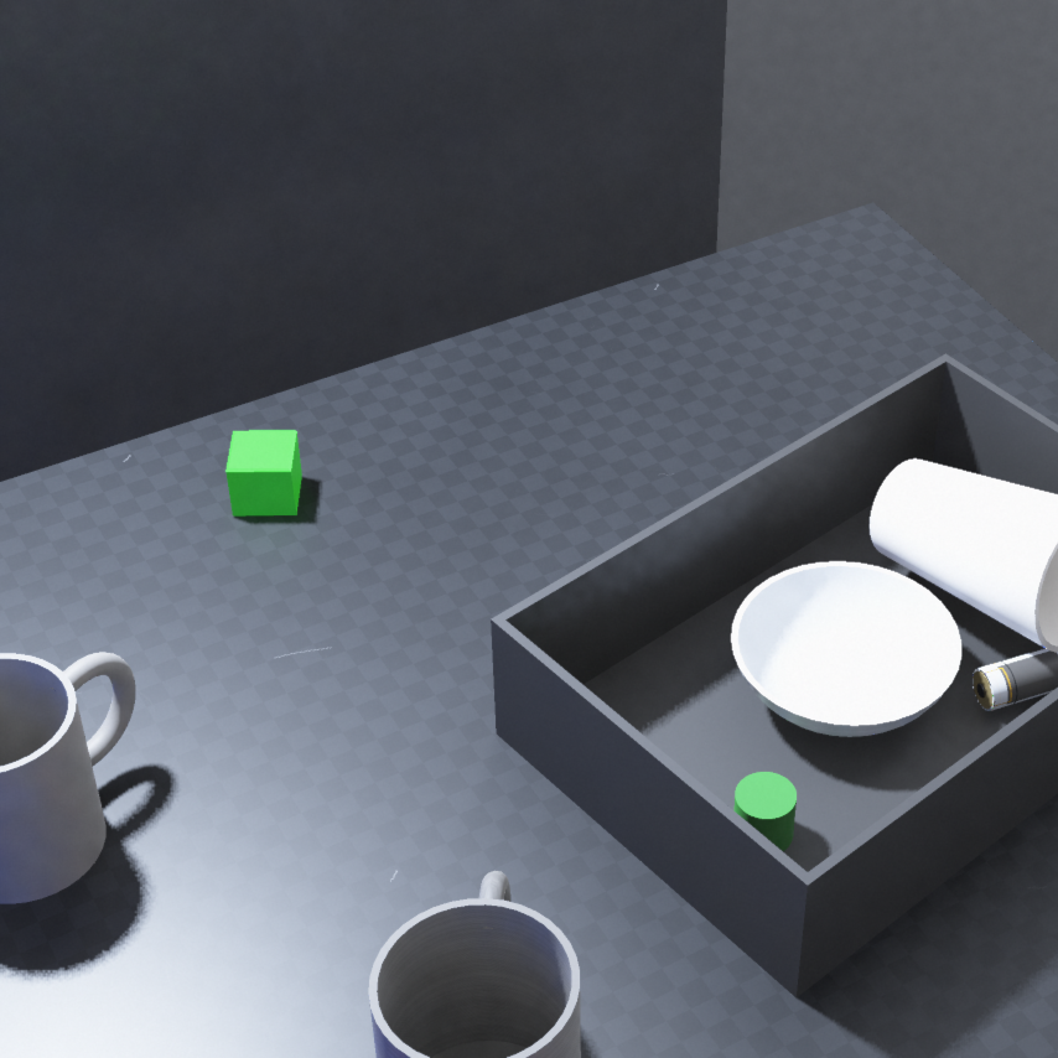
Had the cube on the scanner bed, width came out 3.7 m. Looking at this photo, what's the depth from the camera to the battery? About 103 centimeters from the camera.
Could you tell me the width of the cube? It looks closer to 3.7 centimeters, so I'd double-check that 3.7 m.
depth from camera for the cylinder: Depth: 95 centimeters.
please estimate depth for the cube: Looks like 109.2 centimeters.
